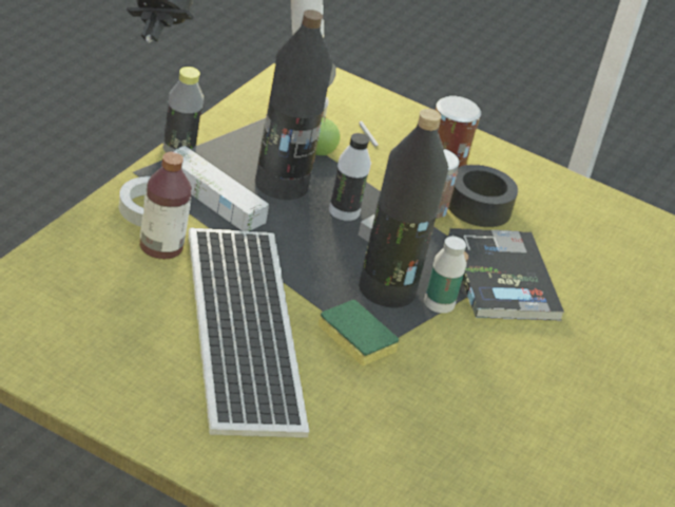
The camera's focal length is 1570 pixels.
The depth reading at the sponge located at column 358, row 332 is 7.3 feet.
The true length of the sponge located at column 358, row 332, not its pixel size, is 0.3 feet.
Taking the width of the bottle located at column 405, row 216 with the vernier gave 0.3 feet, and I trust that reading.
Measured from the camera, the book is 8.4 feet away.
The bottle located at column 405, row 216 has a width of 0.3 feet.
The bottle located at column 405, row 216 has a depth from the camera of 7.8 feet.
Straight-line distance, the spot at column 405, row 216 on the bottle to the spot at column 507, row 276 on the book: 0.9 feet.
